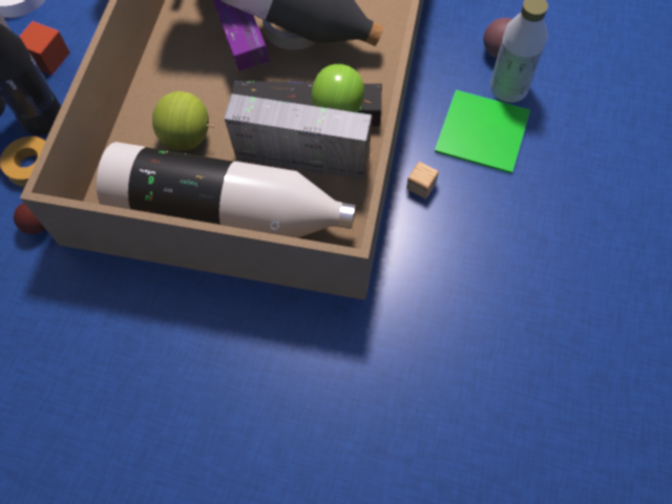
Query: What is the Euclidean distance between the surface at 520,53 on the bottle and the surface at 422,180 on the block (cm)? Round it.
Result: 21 centimeters.
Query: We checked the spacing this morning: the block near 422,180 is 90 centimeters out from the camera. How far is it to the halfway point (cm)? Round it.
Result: 45 centimeters.
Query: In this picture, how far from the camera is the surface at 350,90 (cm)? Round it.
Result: 87 centimeters.
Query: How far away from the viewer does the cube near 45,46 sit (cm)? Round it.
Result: 99 centimeters.
